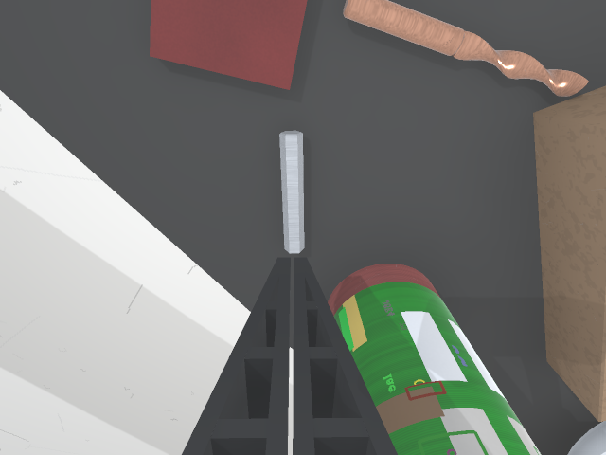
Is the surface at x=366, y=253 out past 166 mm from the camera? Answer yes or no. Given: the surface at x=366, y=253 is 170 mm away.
yes
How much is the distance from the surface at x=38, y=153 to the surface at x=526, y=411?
328 mm
